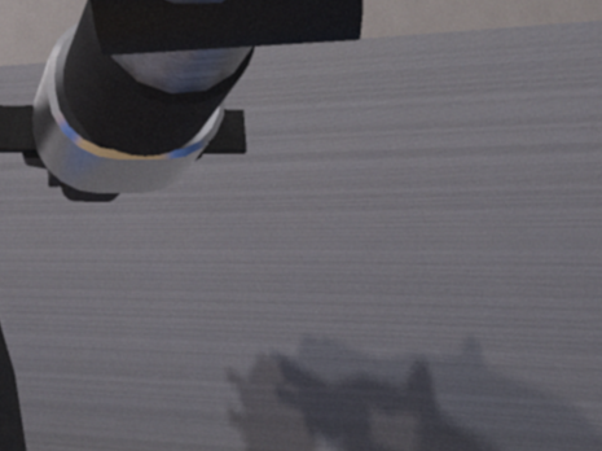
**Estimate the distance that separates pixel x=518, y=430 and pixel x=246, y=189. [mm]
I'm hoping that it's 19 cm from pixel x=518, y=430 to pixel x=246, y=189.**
About 196 mm, straight-line.

